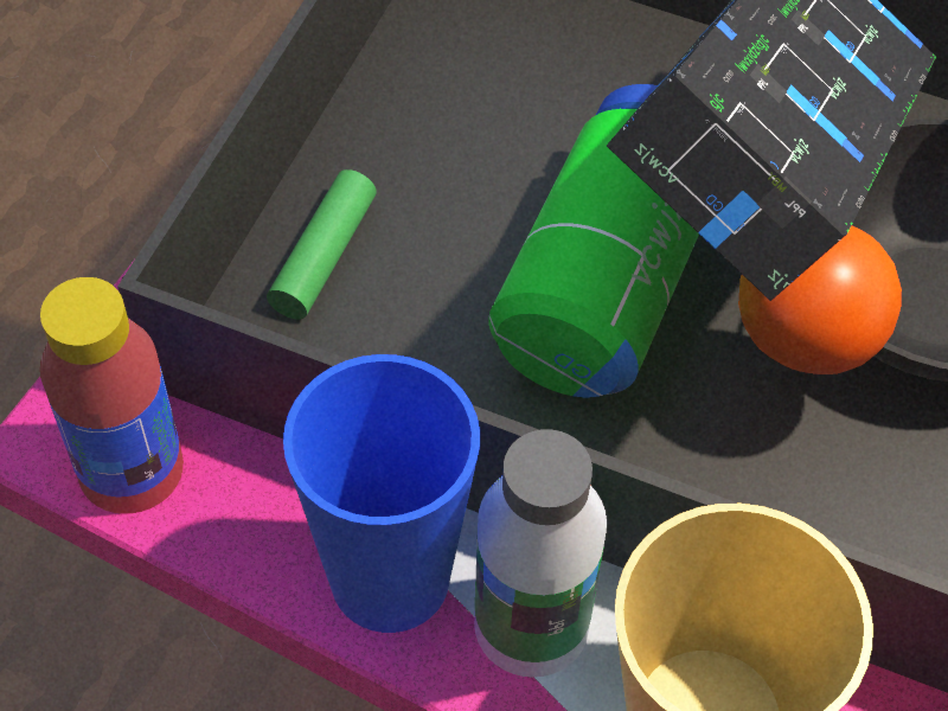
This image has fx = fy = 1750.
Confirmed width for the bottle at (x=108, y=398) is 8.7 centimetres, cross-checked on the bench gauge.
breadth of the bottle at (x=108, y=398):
8.7 centimetres
